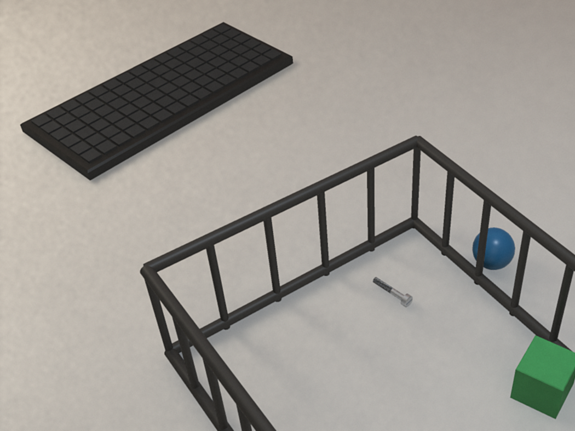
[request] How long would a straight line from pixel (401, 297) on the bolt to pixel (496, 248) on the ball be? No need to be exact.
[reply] 0.1 m.
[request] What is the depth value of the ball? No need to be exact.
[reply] 0.73 m.
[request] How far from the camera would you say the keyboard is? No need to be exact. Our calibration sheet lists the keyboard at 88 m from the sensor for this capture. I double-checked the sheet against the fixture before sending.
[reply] About 0.93 m, going by the photo. Is 88 m a typo?
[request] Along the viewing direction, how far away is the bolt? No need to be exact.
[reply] 0.72 m.
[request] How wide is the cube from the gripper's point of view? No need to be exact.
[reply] 0.04 m.
